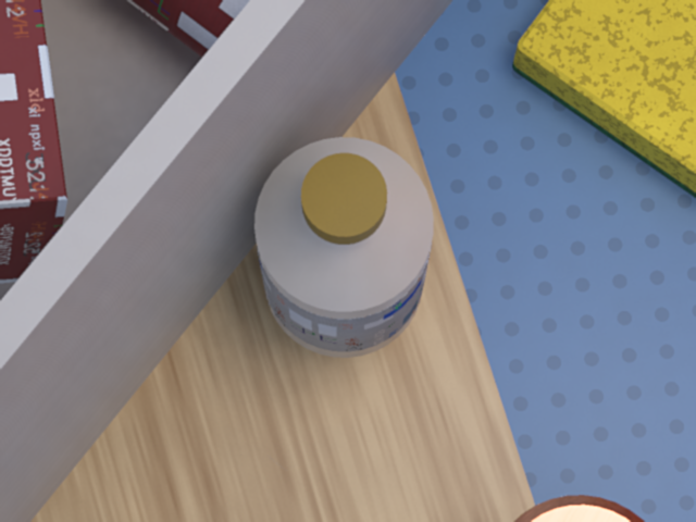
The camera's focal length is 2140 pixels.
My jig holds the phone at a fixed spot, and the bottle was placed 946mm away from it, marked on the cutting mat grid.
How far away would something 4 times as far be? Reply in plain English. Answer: That comes to 3784mm.
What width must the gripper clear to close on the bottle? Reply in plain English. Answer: 79mm wide.
